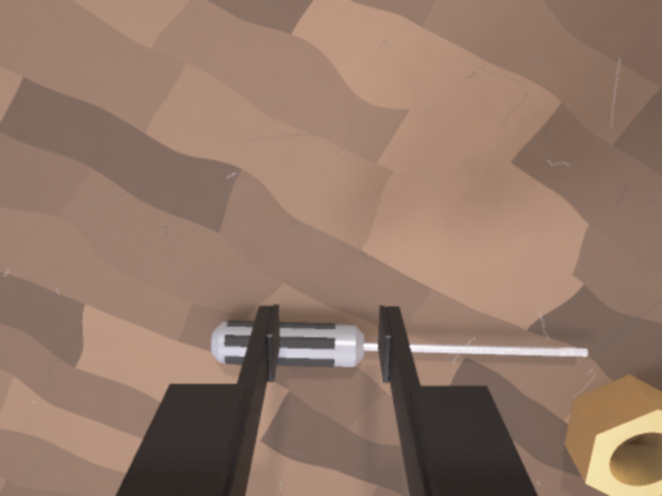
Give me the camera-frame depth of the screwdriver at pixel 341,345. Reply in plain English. 18.9 centimeters from the camera.
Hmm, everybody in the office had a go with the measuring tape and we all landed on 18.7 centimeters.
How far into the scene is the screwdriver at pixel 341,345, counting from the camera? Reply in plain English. It's 18.7 centimeters away.
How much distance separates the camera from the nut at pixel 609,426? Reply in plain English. It's 19.3 centimeters away.
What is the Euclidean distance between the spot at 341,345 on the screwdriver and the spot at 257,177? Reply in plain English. Straight line: 6.2 centimeters.
